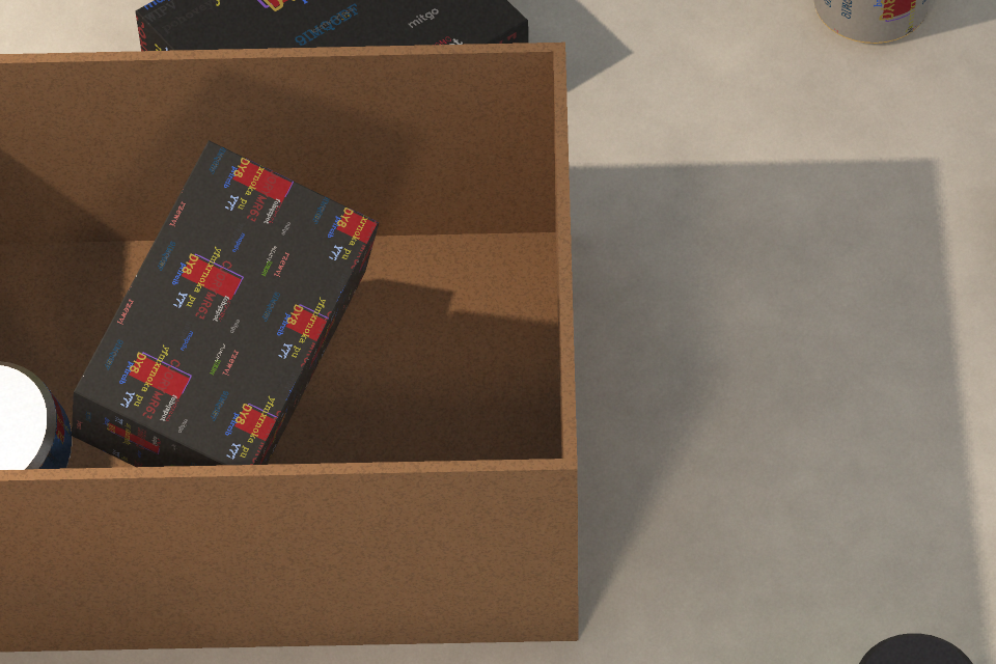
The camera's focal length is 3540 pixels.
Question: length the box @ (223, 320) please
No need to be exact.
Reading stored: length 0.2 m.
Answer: It's 0.2 m.

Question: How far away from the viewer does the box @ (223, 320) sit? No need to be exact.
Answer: 2.2 m.

